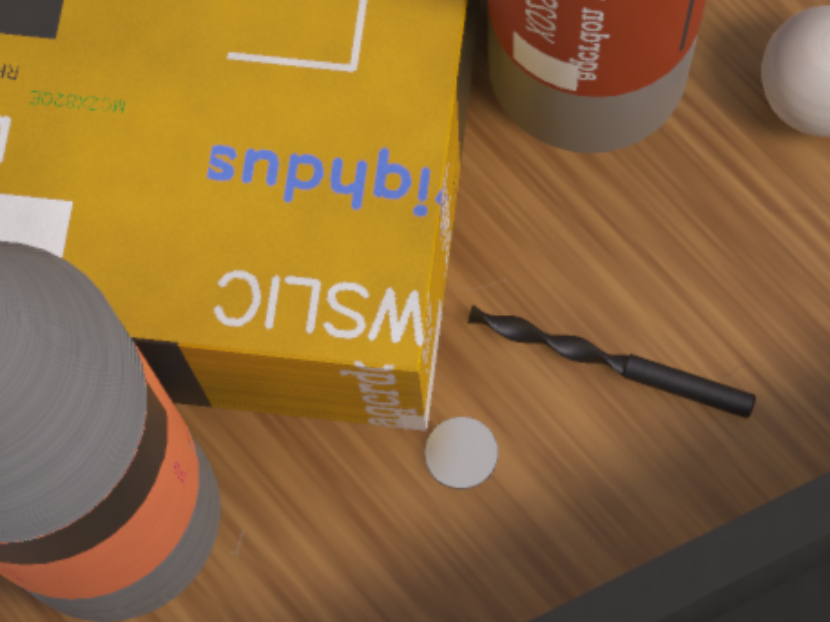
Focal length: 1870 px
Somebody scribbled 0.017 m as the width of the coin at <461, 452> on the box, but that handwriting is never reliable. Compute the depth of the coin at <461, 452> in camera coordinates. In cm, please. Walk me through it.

Physical size ≈ 2.0 cm
Opposite edges: (424, 453), (497, 453)
Size in the image = 497 - 424 = 73 px
Depth = focal length · physical size / size in the image = 1870 · 2.0 / 73 = 51.2 cm
